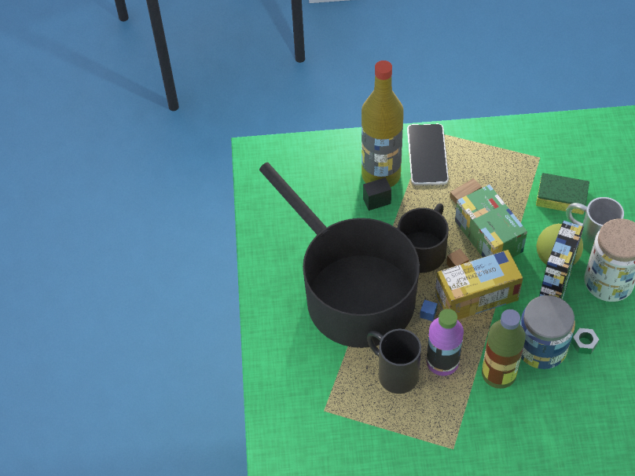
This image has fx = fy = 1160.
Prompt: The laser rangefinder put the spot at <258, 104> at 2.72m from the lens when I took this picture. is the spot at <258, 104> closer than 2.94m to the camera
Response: Yes

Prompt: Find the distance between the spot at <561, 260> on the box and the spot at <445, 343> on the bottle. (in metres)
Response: 0.2m

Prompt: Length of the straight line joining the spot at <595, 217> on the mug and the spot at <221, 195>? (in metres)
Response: 0.98m

